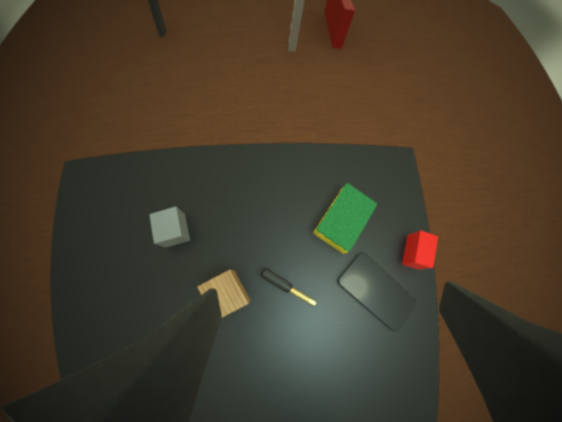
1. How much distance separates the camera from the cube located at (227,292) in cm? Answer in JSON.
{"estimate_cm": 33.9}
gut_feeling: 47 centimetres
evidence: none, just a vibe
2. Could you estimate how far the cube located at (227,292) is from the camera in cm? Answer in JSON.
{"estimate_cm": 33.9}
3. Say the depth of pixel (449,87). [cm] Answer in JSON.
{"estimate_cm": 175.4}
